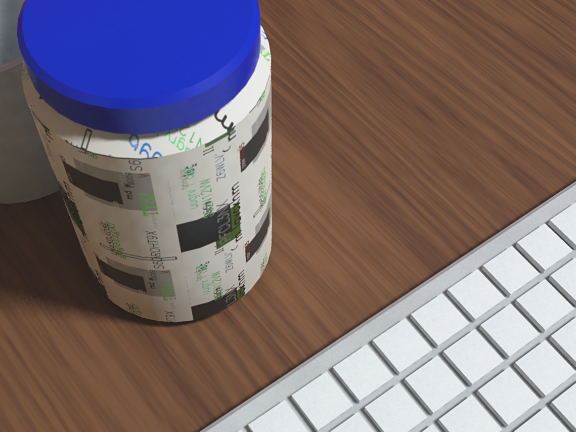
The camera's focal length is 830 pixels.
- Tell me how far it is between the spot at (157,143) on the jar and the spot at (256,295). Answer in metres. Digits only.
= 0.119
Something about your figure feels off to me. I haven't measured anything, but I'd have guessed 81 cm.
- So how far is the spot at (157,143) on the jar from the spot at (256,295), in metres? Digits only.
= 0.119
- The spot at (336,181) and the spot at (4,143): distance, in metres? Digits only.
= 0.143
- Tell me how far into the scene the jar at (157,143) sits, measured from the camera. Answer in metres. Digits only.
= 0.242
